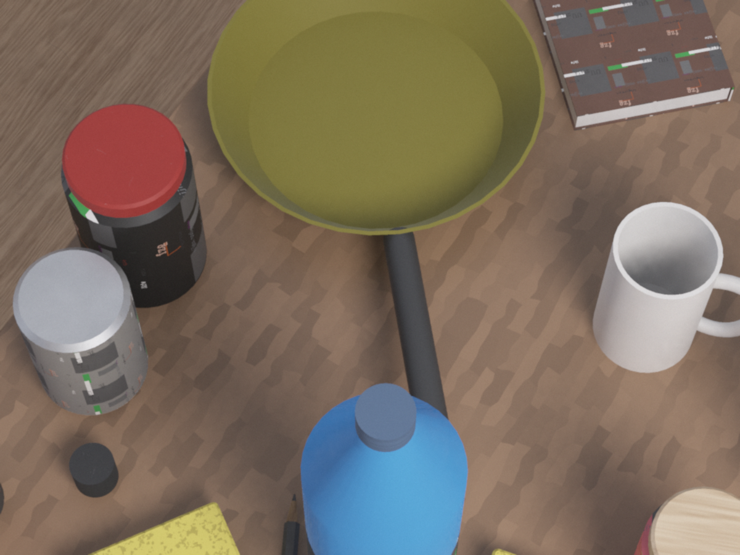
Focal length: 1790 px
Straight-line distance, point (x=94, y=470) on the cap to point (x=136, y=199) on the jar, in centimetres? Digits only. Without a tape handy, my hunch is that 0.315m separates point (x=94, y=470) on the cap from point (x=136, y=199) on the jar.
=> 18.2
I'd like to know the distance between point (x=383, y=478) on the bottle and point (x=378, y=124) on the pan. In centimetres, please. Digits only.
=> 46.2
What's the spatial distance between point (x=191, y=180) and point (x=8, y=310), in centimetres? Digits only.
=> 99.9
